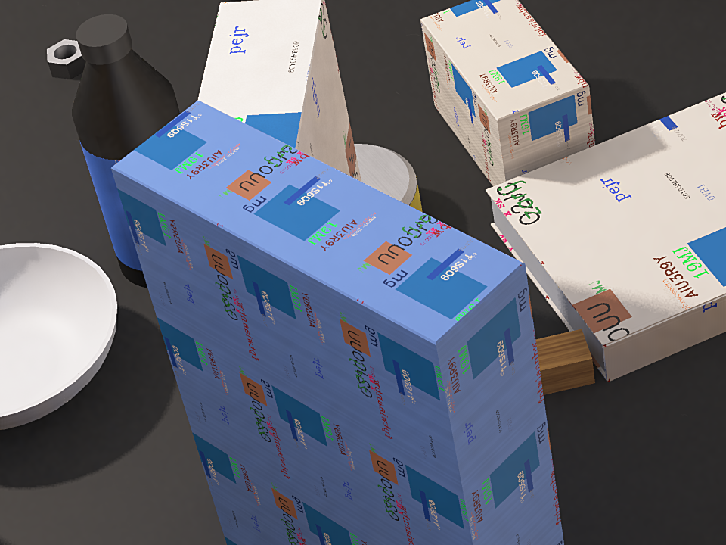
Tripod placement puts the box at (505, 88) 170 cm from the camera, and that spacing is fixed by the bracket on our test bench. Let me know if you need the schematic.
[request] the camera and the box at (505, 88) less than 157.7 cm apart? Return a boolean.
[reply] False
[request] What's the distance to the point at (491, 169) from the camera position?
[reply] ~174.4 cm.
